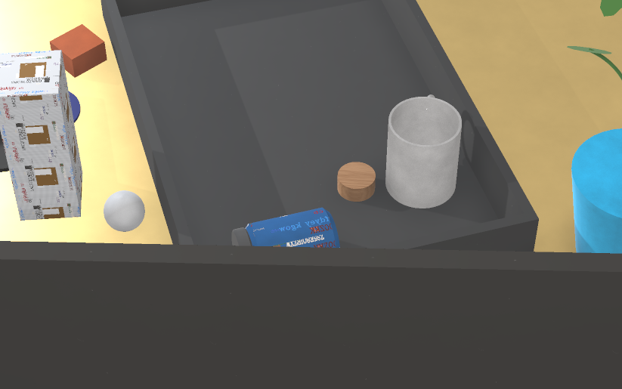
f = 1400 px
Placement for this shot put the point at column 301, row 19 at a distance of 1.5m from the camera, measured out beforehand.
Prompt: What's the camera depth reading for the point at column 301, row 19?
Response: 1.5m

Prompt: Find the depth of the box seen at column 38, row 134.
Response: Roughly 1.22m

